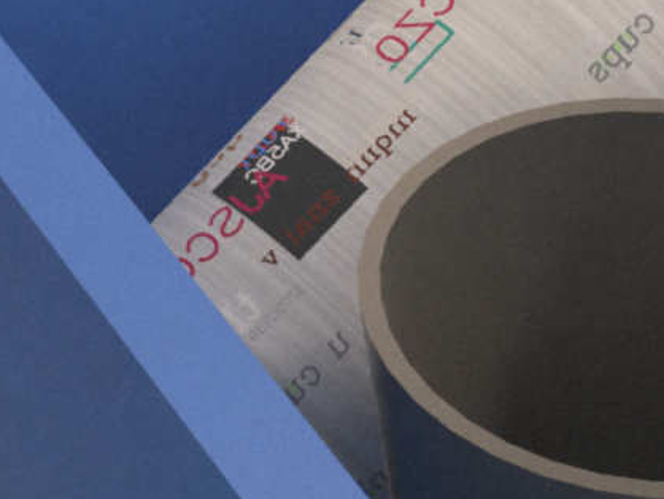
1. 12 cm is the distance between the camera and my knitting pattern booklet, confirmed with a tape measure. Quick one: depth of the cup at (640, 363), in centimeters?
59.8
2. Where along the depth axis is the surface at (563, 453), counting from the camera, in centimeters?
60.6
